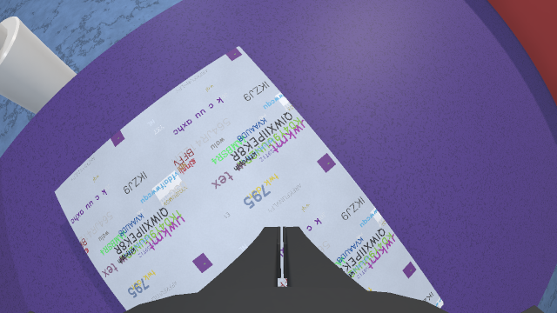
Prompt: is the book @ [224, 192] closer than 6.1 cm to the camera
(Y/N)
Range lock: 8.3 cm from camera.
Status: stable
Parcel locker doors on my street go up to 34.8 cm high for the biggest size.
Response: N

